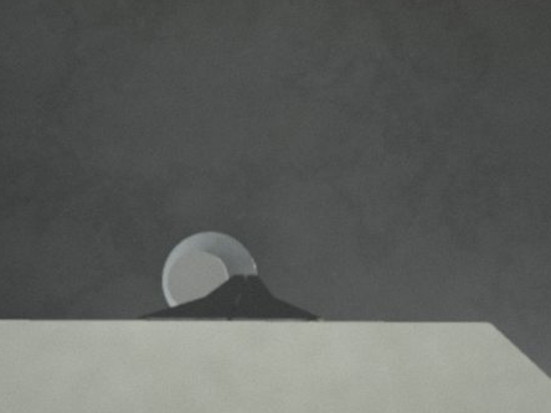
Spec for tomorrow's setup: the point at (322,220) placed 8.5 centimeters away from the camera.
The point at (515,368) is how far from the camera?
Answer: ~6.1 centimeters.
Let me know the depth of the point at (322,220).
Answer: ~37.9 centimeters.
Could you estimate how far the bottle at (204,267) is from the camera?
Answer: ~20.3 centimeters.
